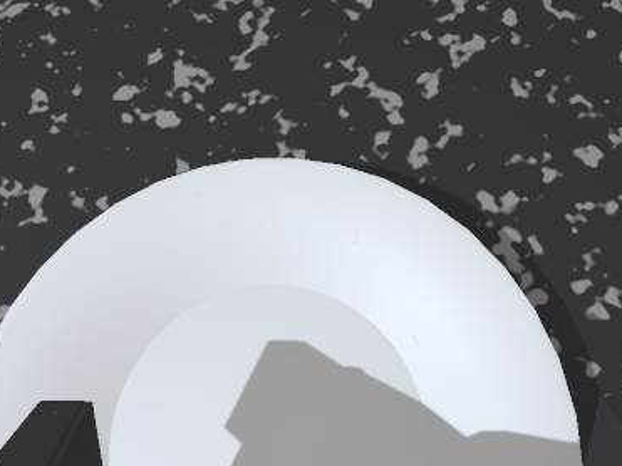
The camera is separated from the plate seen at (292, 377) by 16.2 centimeters.
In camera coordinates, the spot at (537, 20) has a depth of 20.1 centimeters.
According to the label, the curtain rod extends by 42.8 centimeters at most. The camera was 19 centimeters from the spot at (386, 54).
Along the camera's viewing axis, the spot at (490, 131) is 17.7 centimeters out.
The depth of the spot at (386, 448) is 14.5 centimeters.
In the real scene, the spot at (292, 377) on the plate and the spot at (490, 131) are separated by 9.5 centimeters, point to point.
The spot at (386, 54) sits 19 centimeters from the camera.
